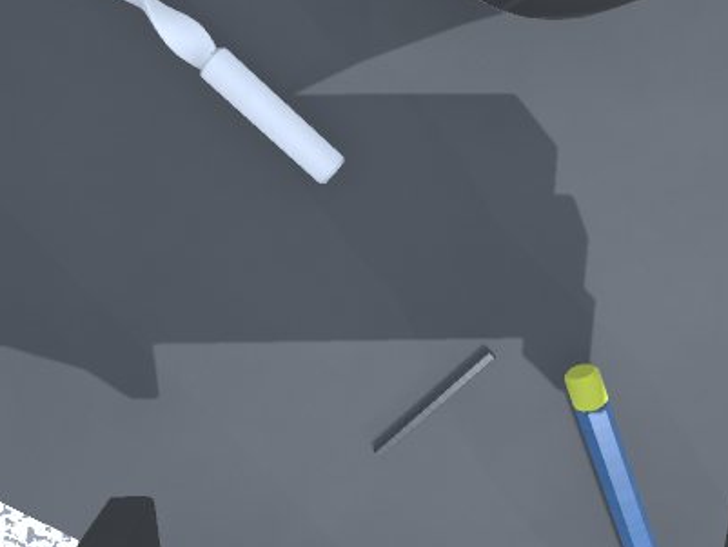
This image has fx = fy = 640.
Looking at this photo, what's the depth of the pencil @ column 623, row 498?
Approx. 17.1 centimeters.
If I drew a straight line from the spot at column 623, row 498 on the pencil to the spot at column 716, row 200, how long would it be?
Approx. 8.3 centimeters.
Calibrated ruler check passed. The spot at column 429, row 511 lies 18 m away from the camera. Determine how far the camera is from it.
18 m can't be right. It looks like about 18.3 centimeters.
